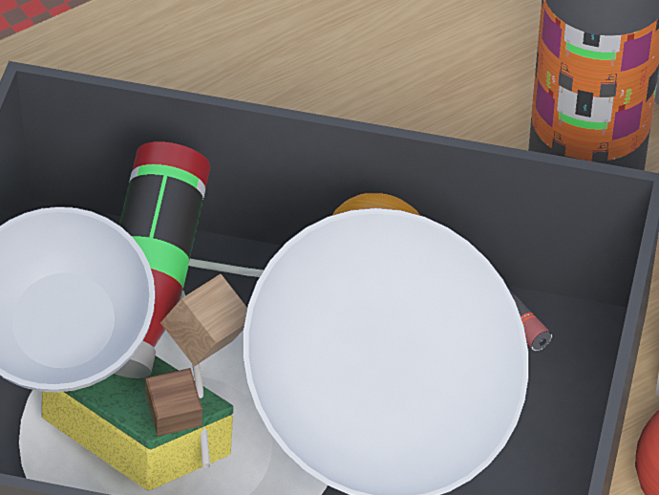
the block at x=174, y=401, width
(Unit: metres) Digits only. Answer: 0.03
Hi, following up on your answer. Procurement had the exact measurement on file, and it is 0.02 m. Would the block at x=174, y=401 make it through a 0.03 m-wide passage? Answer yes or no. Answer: Yes
